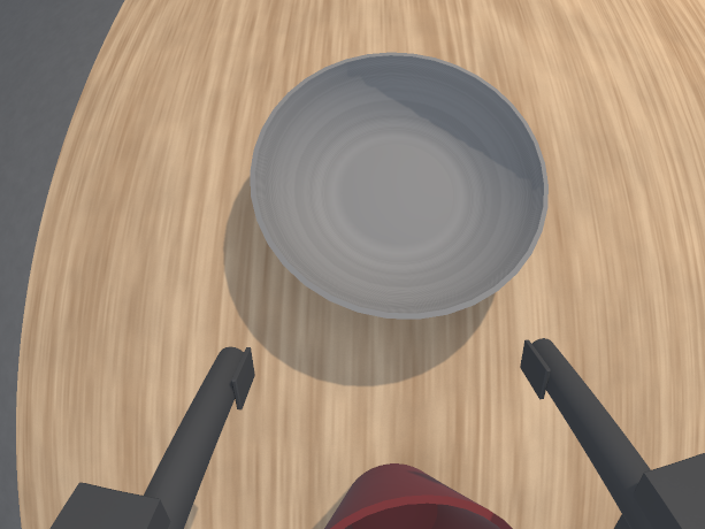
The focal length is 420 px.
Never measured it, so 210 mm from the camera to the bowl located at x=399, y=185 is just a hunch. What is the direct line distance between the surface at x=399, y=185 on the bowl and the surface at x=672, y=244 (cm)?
22 centimetres

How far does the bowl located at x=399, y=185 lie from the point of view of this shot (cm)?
27.1 centimetres

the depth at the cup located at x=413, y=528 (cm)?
21.3 centimetres

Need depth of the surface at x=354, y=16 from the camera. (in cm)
32 centimetres

